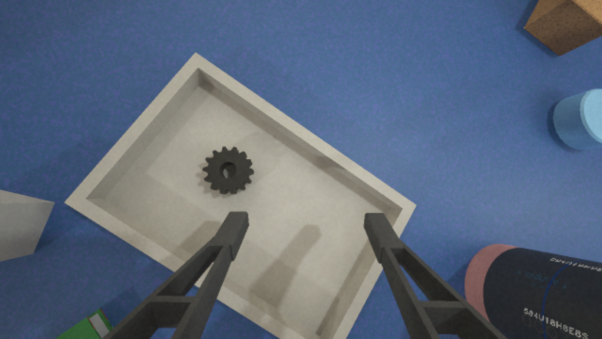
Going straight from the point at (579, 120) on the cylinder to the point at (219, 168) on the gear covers 0.285 metres.
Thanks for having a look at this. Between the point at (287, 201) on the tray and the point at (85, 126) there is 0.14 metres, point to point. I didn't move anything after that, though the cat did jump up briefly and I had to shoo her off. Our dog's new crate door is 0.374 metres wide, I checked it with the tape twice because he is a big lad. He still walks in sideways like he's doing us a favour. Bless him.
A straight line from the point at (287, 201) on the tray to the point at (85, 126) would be 0.14 metres long.
